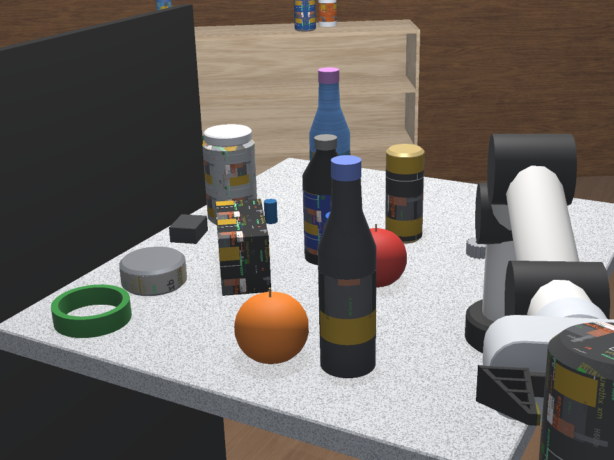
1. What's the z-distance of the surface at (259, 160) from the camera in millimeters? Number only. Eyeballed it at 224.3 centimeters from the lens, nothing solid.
3005
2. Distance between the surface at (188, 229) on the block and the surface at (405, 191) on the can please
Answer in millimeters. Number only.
313
